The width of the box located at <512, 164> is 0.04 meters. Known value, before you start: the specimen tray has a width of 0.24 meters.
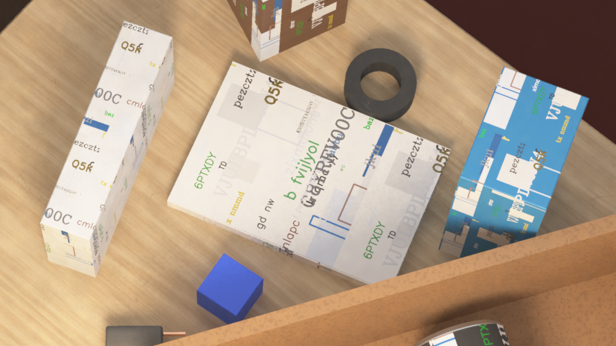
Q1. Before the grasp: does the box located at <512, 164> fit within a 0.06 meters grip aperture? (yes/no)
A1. Yes.

